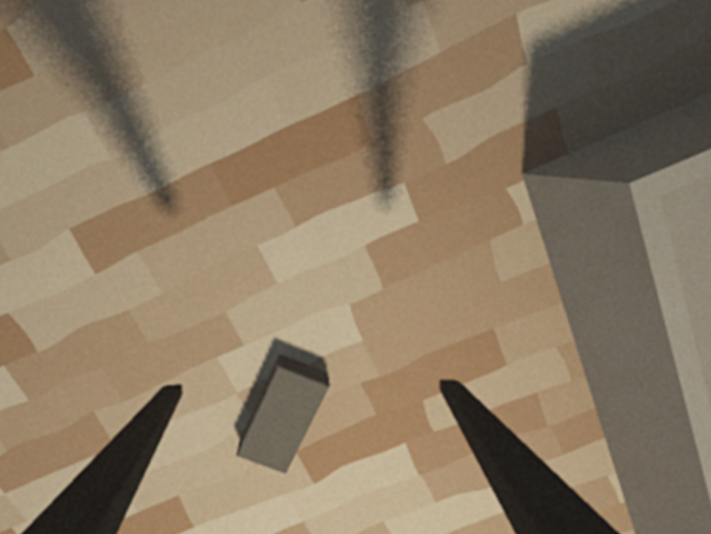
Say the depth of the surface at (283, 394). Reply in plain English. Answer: The depth is 7 inches.
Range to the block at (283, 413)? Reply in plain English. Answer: 8 inches.
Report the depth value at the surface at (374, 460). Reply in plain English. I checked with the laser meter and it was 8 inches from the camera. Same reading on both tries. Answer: The depth is 8 inches.
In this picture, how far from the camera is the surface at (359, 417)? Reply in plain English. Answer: The depth is 8 inches.
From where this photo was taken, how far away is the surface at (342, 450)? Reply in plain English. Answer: Depth: 8 inches.
